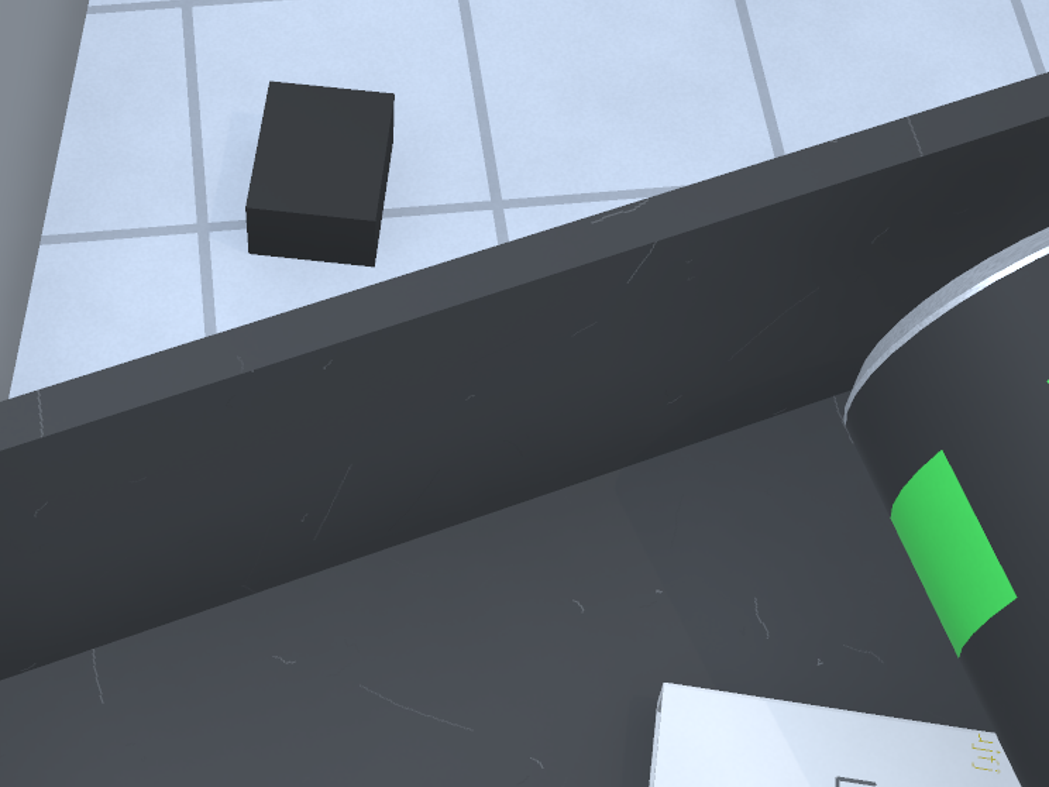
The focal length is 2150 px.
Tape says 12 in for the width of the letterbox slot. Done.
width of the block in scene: 1 in.
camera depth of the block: 15.9 in.
